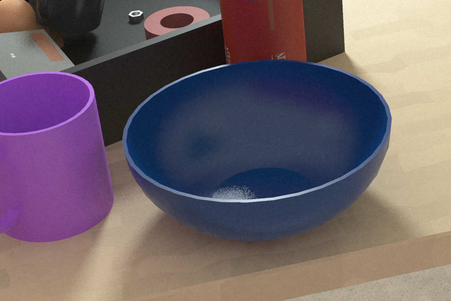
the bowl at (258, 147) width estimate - 7.2 in
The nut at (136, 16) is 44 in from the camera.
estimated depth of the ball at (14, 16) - 40.1 in
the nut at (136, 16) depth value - 44 in
